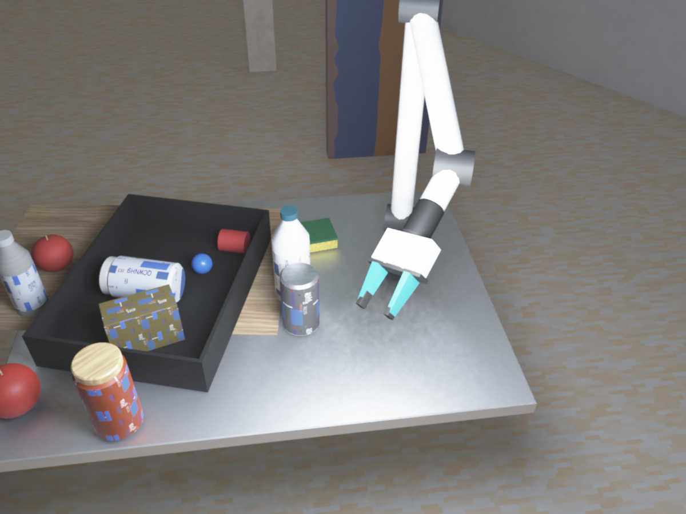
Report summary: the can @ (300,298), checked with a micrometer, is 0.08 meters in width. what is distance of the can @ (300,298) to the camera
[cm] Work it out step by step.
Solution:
Real span ≈ 8.0 cm (your figure)
Edge pixels: (281, 299), (318, 298)
Apparent span = √((318 - 281)² + (299 - 298)²) = 37 px
Focal length ≈ 630 px
Distance from the camera = focal length · real span / apparent span = 630 · 8.0 / 37 = 136.2 cm
